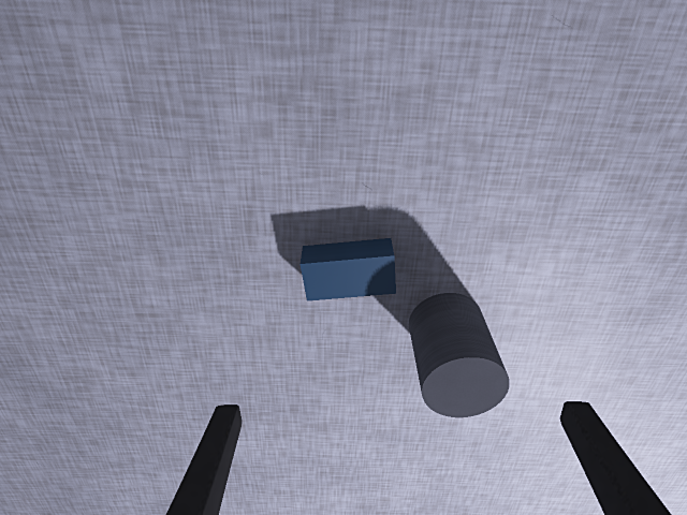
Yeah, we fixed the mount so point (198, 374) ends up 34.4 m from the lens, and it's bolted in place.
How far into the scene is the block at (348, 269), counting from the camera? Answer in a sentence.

The depth is 26.7 centimetres.

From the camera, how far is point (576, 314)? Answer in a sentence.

I'd estimate 31.4 centimetres.

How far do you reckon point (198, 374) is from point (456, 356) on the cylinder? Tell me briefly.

~20.1 centimetres

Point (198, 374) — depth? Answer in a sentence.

I think there's been a mix-up: it looks like 34.4 centimetres, not 34.4 m.

